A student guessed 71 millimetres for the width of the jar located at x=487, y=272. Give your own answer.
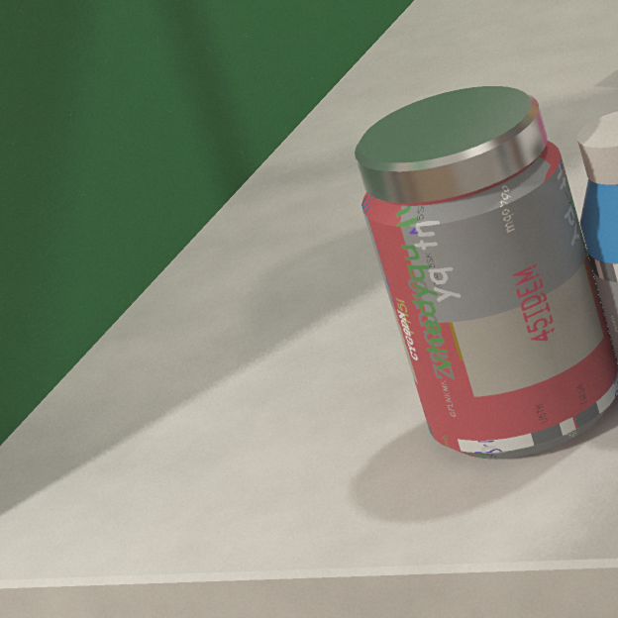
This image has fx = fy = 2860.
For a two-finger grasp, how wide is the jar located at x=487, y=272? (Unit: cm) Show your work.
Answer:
Depth ≈ 92.3 cm
Edges: (390, 301), (584, 245)
Size in the image = √((584 - 390)² + (301 - 245)²) = 202 px
Actual size = depth × size in the image / focal length = 92.3 × 202 / 2860 = 6.5 cm
